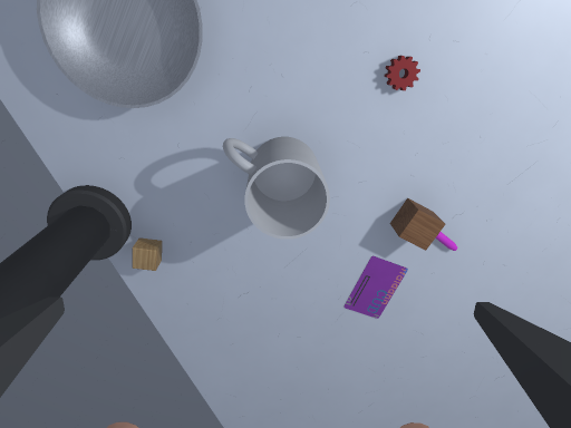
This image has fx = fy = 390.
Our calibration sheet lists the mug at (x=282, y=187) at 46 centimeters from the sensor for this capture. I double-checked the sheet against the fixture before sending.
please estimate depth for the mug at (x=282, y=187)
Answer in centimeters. 46
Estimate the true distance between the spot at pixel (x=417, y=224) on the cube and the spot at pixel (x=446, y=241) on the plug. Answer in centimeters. 6.9
